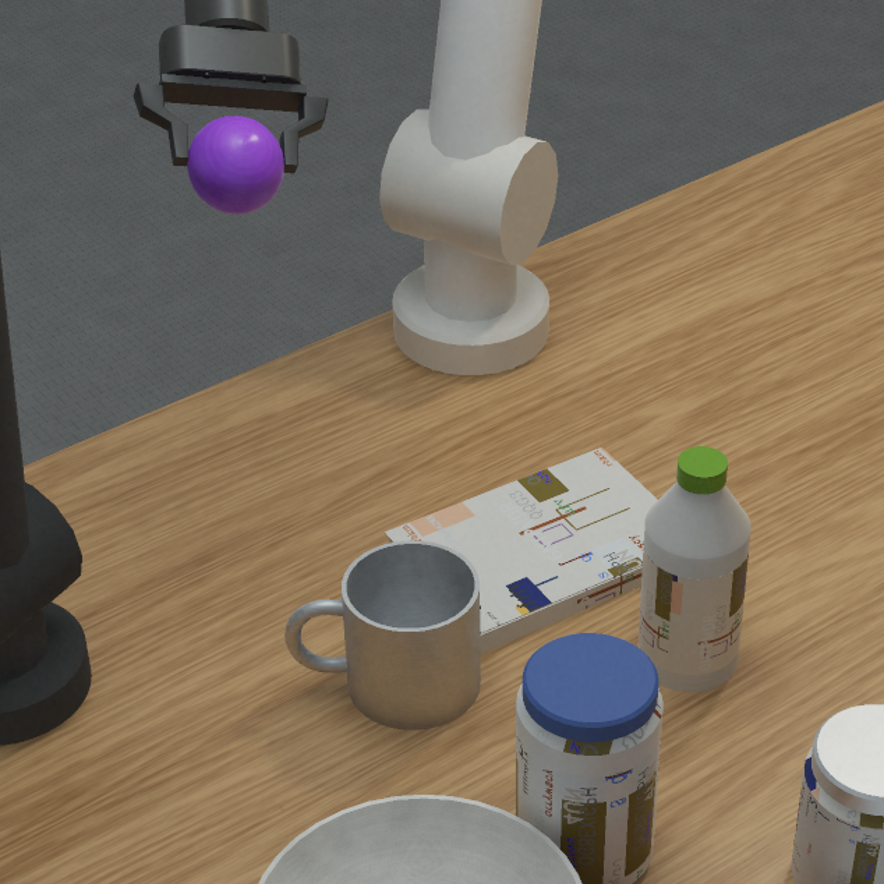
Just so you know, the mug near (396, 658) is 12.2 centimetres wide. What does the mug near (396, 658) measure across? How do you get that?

Actual size = 12.2 cm (as stated)
Answer: 12.2 cm
